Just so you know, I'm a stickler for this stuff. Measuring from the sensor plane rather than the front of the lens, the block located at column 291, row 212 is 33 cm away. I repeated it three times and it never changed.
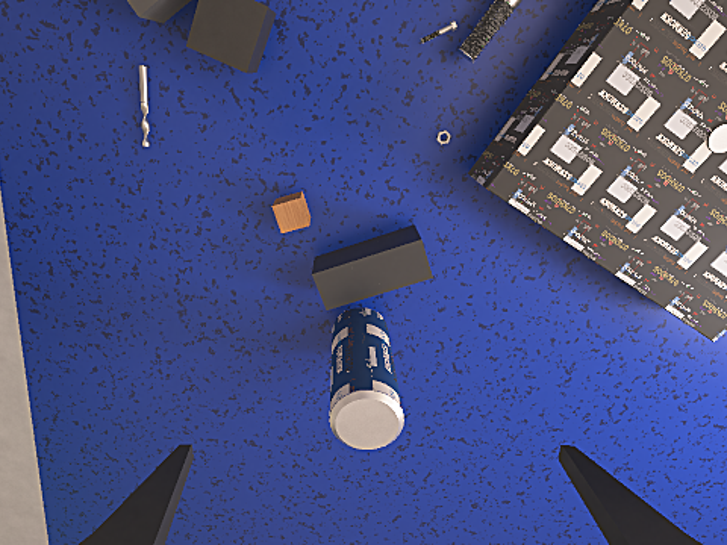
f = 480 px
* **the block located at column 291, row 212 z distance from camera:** 33 cm.
